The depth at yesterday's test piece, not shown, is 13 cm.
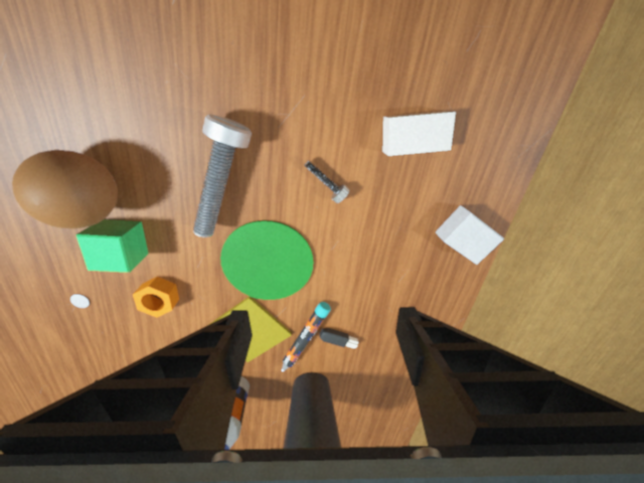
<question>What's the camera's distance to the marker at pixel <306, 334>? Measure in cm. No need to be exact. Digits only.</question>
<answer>35</answer>
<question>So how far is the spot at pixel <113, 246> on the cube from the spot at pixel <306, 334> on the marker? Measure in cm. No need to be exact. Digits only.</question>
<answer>23</answer>
